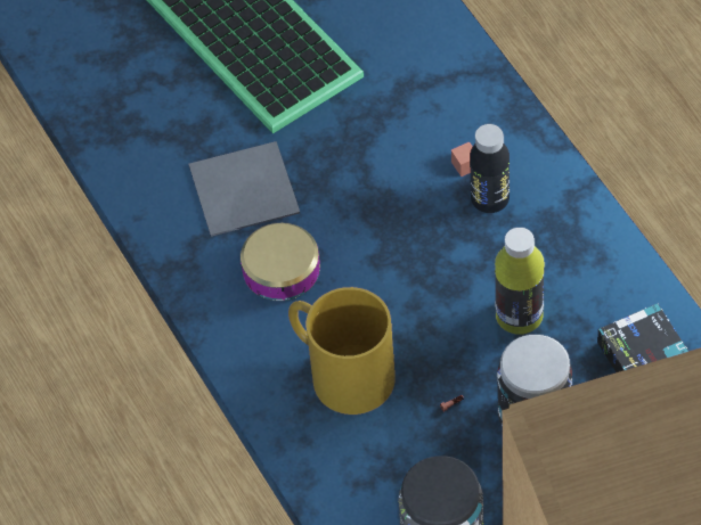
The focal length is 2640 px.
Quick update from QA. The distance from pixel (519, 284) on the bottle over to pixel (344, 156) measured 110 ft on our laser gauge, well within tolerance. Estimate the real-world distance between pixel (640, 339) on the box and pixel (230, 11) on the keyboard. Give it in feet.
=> 2.2 ft
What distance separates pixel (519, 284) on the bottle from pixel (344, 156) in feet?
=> 110 ft can't be right. It looks like about 1.1 ft.
